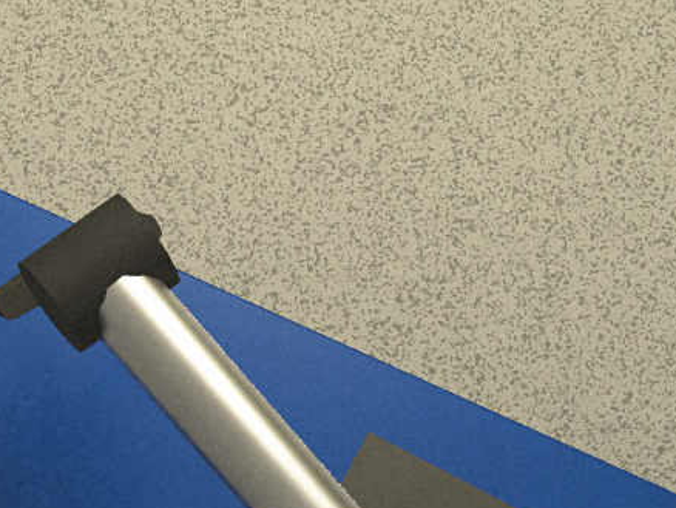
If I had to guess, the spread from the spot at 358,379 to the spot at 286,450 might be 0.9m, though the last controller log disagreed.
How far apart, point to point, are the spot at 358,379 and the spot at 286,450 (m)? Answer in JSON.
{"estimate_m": 0.47}
